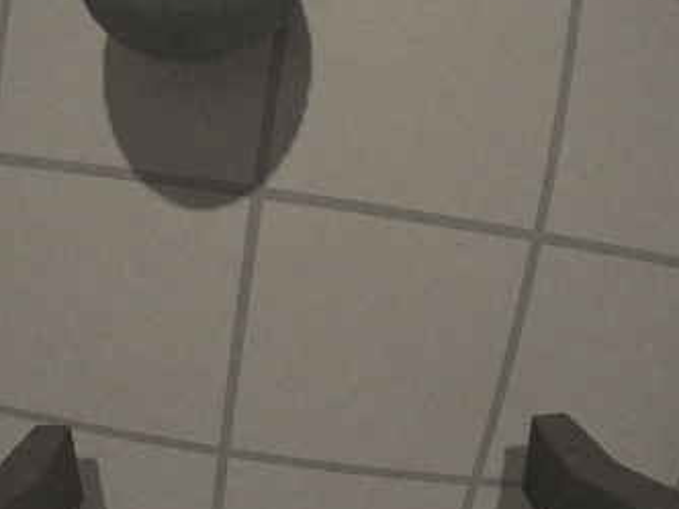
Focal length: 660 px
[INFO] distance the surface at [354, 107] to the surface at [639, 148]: 0.06 m.
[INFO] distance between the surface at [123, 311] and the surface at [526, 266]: 0.082 m.
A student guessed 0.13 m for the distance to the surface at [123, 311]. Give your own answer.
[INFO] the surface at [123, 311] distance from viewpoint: 0.128 m.
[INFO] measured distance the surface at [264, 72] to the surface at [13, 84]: 0.051 m.
